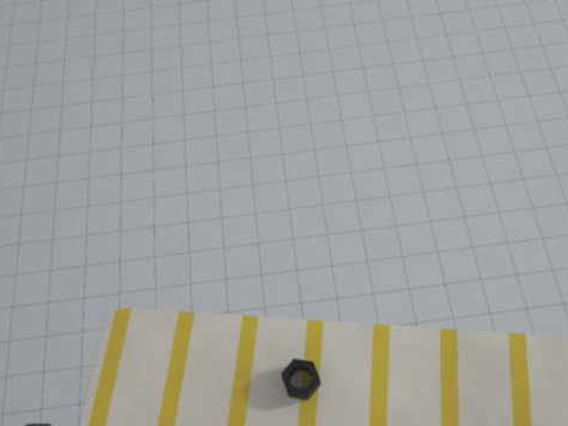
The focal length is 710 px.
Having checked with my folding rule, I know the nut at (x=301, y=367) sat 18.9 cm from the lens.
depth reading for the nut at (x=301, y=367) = 18.9 cm
